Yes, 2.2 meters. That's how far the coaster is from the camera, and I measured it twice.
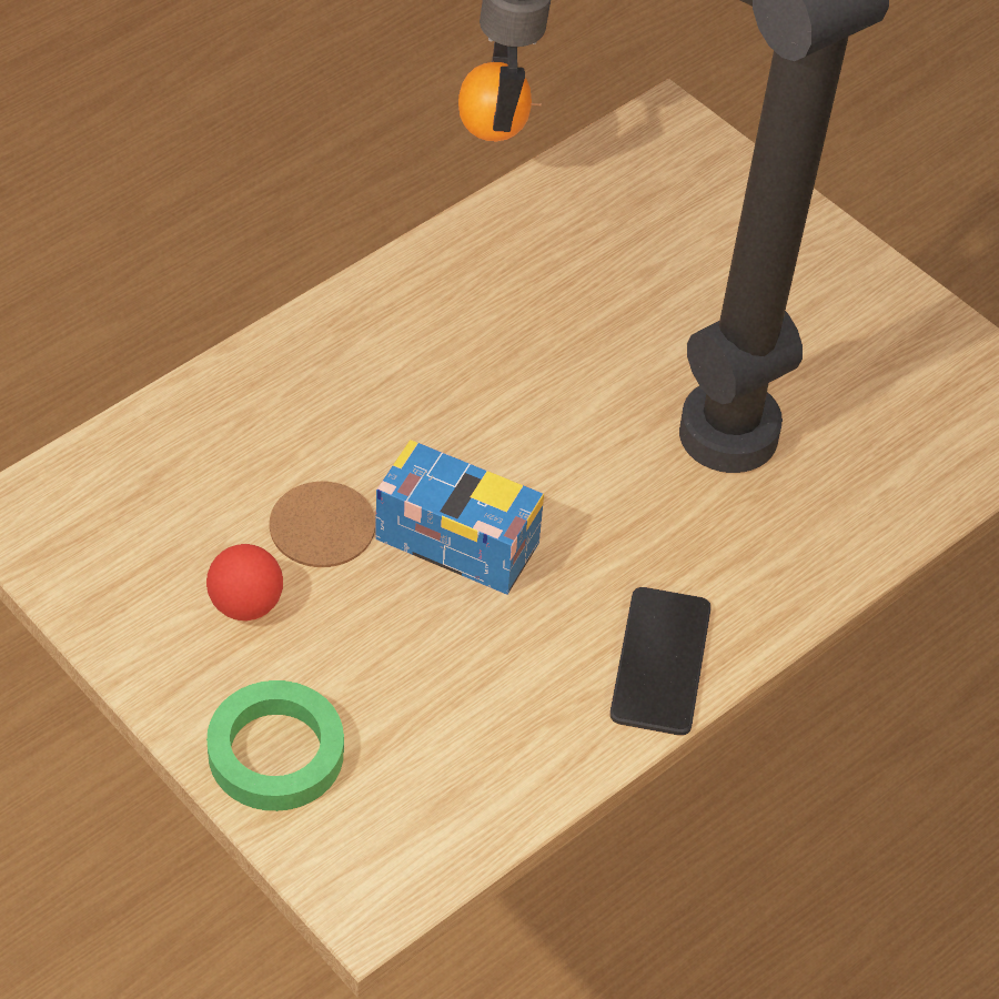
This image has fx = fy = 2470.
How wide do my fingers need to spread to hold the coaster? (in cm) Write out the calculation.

Distance ≈ 220.0 cm (as stated)
Endpoints: (270, 524), (374, 524)
Size in pixels = 374 - 270 = 104 px
True size = distance * size in pixels / focal length = 220.0 * 104 / 2470 = 9.3 cm
